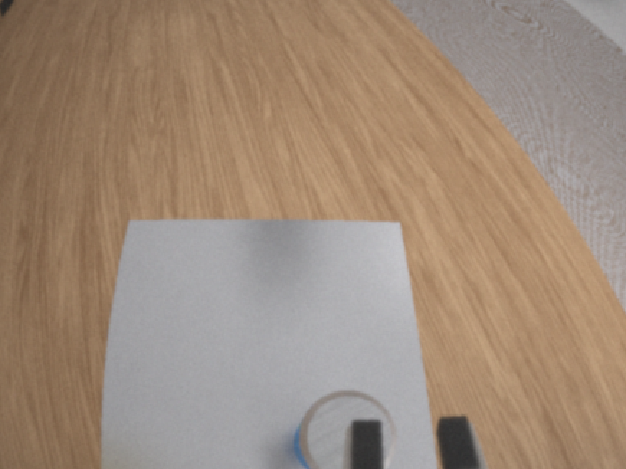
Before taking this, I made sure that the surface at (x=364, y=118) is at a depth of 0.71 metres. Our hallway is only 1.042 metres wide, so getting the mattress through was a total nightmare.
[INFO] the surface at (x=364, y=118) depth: 0.71 metres.
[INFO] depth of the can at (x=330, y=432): 0.248 metres.
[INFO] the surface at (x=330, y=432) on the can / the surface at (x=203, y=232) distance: 0.369 metres.
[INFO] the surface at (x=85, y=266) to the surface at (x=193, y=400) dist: 0.257 metres.
